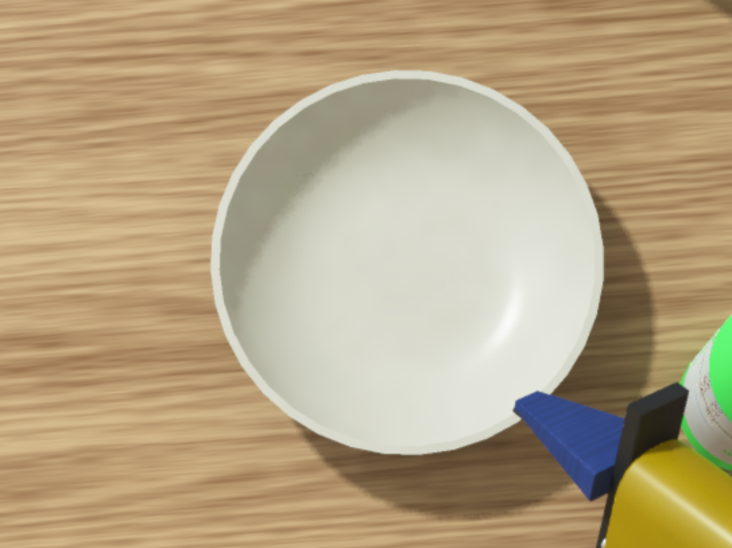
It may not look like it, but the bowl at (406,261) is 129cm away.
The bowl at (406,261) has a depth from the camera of 129cm.
